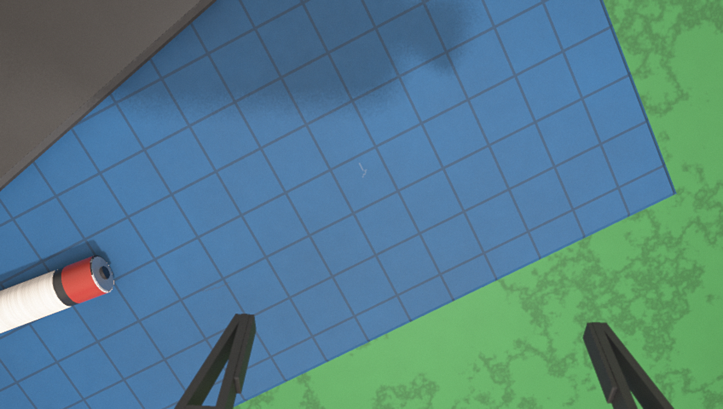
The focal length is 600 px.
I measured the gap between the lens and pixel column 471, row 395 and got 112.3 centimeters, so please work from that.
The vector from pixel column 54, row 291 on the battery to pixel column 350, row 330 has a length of 10.9 centimeters.
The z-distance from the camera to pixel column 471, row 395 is 112.3 centimeters.
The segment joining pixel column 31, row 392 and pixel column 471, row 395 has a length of 99.1 centimeters.
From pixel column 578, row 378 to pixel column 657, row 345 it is 15.9 centimeters.
